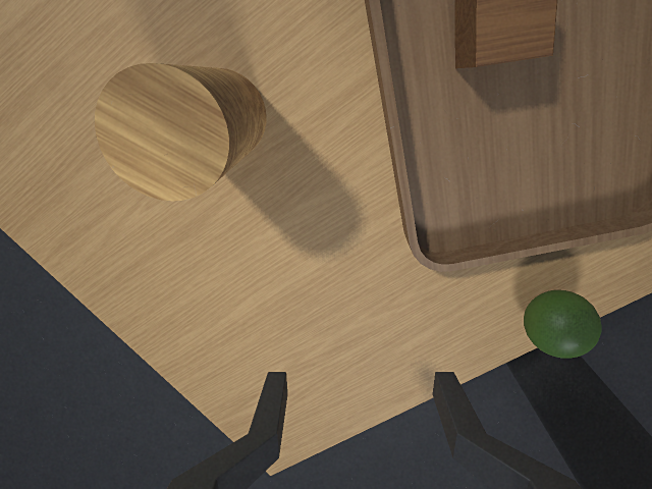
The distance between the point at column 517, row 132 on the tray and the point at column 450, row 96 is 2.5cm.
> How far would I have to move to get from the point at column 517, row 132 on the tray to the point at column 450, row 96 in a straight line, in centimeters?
2.5cm
